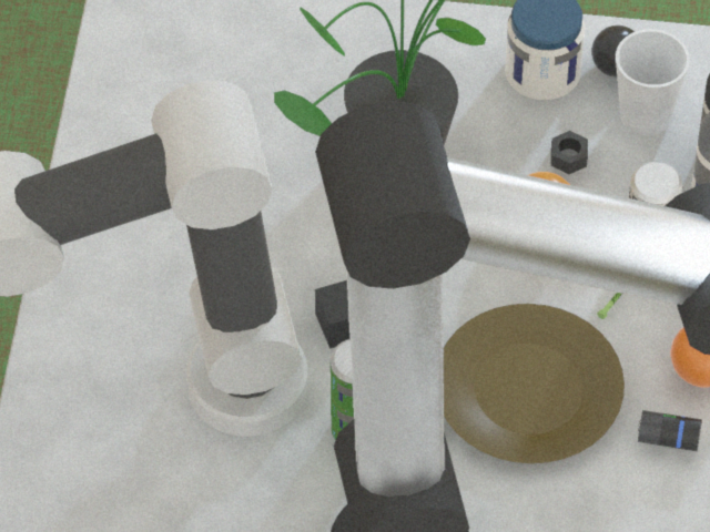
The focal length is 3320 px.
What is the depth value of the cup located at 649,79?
358 centimetres

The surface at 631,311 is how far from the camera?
344 centimetres

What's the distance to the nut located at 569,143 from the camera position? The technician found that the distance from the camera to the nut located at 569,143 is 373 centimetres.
373 centimetres

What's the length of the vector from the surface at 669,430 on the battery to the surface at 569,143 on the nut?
40 centimetres

